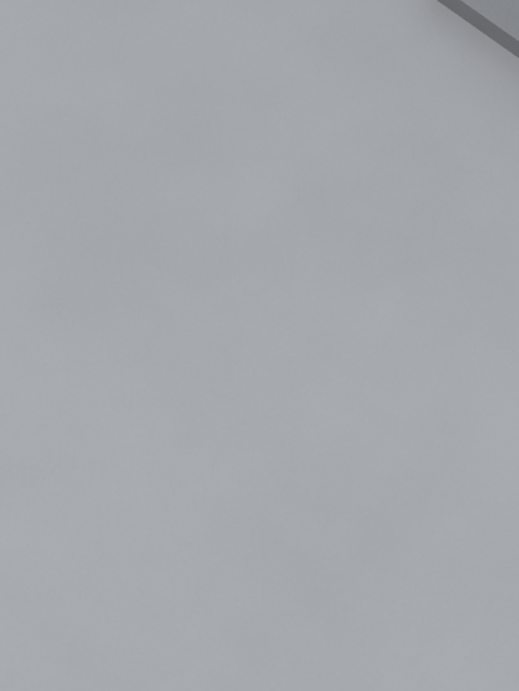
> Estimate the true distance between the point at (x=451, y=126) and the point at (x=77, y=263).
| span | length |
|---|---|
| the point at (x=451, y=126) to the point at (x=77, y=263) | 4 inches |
4 inches
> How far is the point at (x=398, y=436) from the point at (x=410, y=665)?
2.3 inches
